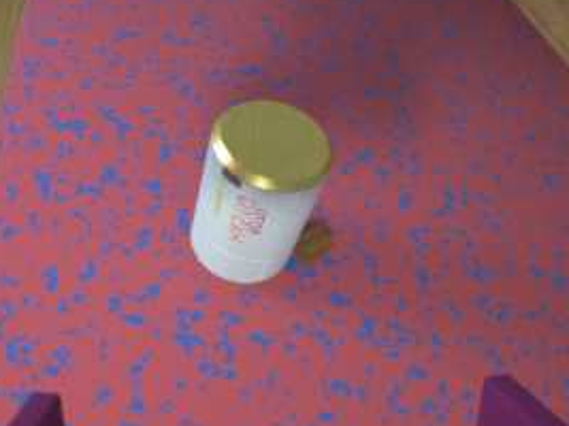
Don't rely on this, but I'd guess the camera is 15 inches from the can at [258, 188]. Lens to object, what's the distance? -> roughly 11.5 inches
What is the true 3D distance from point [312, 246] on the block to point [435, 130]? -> roughly 9.1 inches
